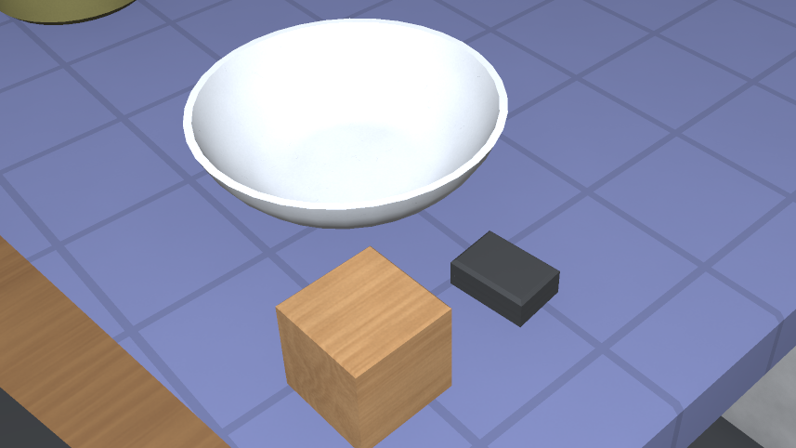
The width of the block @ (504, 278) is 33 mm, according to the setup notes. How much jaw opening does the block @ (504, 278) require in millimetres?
33 mm
